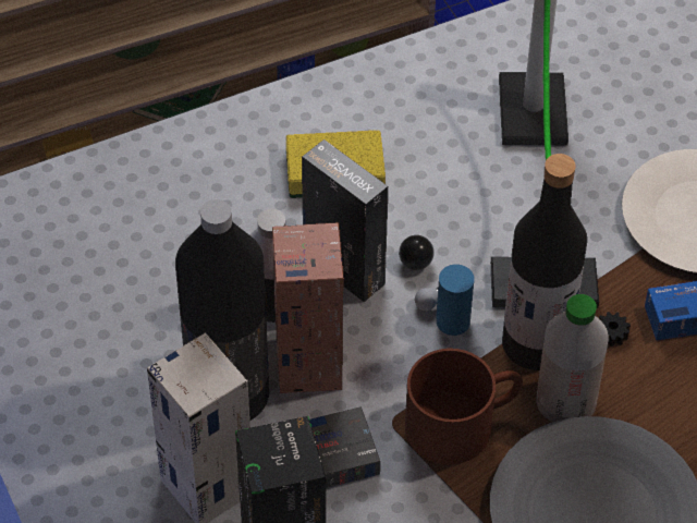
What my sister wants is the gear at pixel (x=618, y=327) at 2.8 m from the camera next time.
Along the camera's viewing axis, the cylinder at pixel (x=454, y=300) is 2.2 m out.
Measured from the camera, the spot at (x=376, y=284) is 2.3 m away.
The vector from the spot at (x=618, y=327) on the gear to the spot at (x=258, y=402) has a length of 0.4 m.
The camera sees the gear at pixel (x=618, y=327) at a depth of 2.3 m.
